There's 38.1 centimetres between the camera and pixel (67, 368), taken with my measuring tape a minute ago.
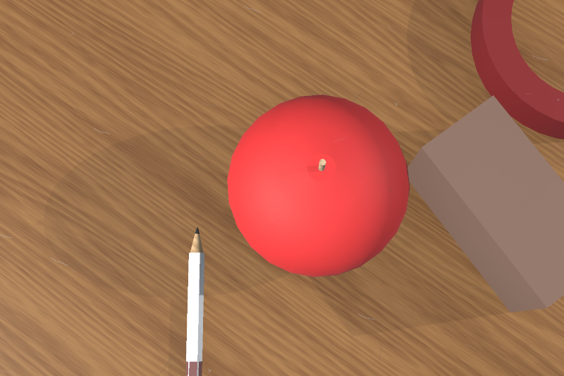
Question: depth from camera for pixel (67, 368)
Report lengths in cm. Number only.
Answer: 38.1

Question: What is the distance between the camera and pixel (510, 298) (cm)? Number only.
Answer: 36.9

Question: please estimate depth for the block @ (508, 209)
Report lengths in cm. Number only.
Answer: 33.7

